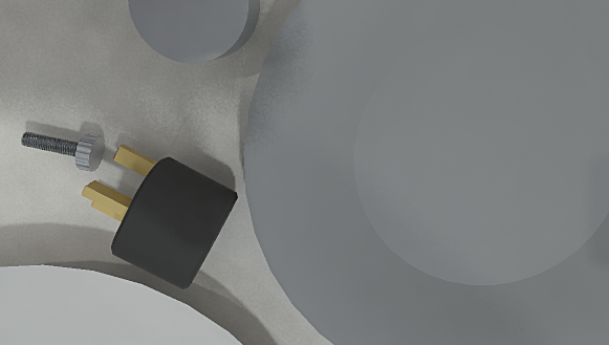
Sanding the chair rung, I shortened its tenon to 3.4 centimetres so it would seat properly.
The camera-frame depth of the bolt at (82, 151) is 22.2 centimetres.
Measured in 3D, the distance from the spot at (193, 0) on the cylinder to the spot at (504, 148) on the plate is 12.8 centimetres.
